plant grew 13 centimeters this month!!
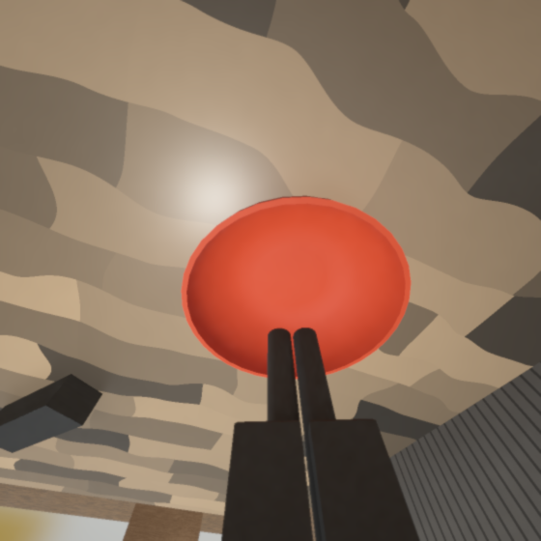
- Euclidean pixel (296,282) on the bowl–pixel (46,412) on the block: 25.5 centimeters
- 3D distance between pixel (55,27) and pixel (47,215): 10 centimeters
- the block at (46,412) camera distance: 21.5 centimeters
